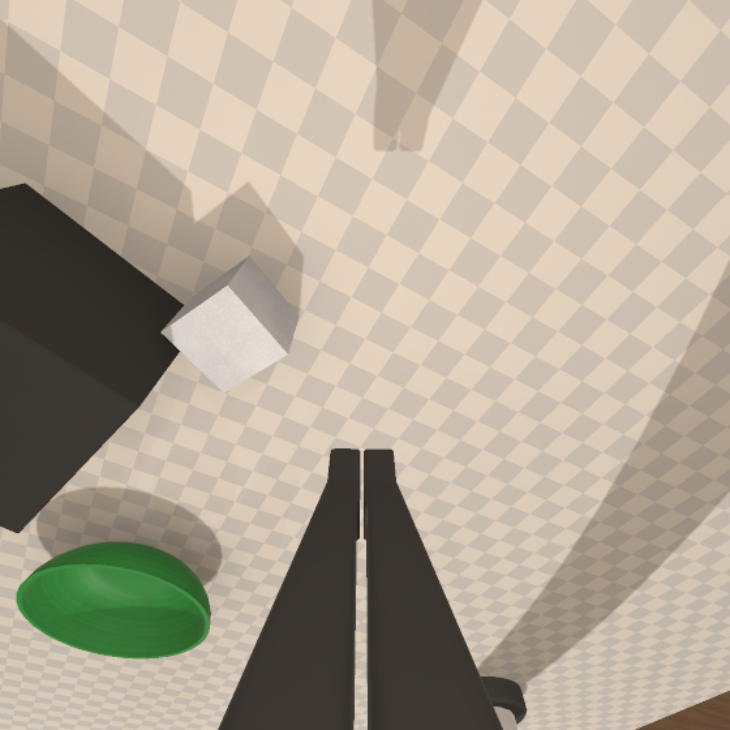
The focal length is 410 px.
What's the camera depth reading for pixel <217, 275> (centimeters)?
18.4
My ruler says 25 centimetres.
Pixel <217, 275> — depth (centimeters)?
25
